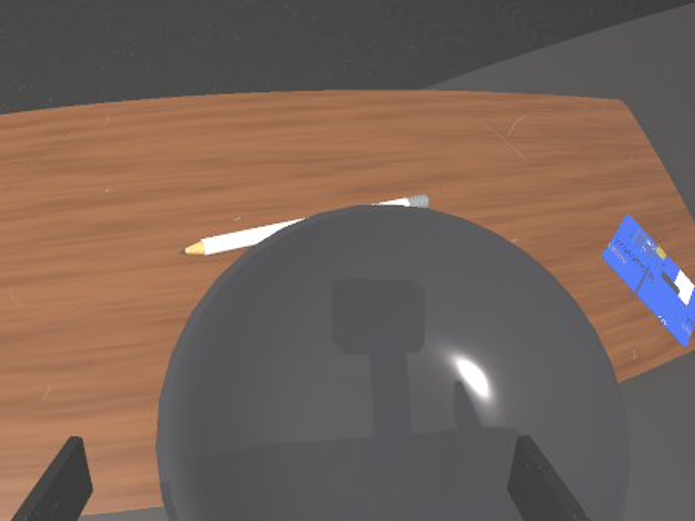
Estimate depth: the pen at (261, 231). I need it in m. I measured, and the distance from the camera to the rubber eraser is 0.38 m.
0.25
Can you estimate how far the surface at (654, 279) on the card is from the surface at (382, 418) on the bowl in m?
0.22
